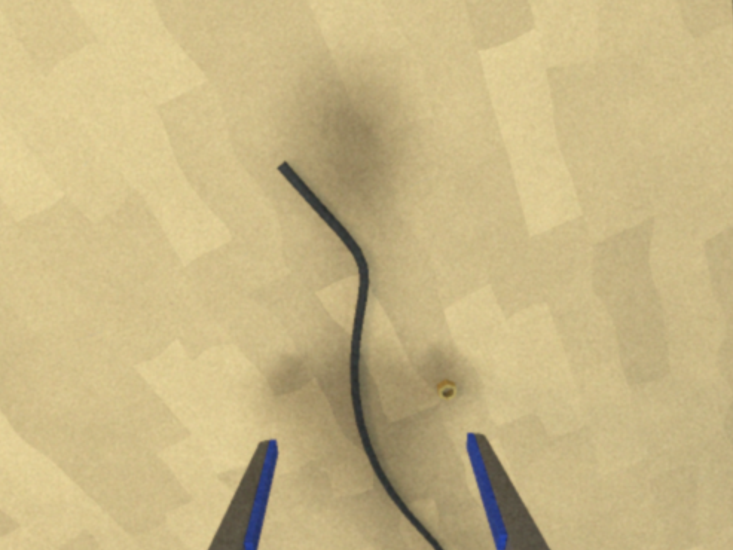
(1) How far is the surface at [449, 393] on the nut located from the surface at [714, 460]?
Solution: 18.6 cm
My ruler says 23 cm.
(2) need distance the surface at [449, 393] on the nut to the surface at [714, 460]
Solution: 23 cm
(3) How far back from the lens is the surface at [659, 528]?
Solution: 37.1 cm
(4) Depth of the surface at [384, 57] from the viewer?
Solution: 22.2 cm
